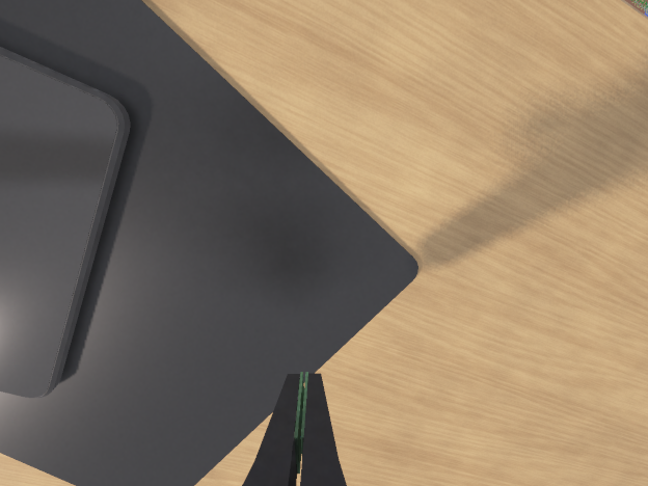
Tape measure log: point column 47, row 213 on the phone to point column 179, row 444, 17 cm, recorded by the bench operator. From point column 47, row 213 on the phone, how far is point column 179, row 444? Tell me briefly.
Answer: 17 cm
